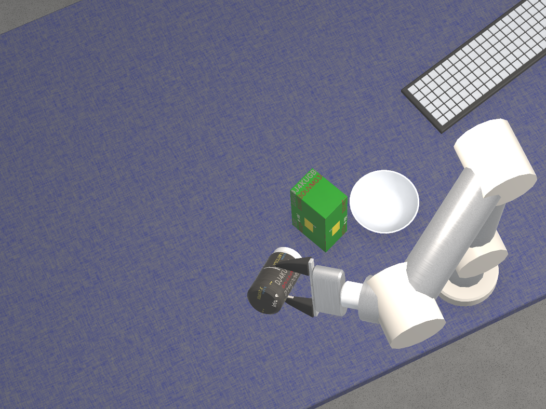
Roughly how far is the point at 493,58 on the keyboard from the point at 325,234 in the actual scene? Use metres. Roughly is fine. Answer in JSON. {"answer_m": 0.6}
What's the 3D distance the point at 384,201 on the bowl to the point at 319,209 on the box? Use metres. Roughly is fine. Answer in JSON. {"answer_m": 0.2}
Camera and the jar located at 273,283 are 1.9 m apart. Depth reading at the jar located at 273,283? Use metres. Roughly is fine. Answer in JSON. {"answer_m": 1.9}
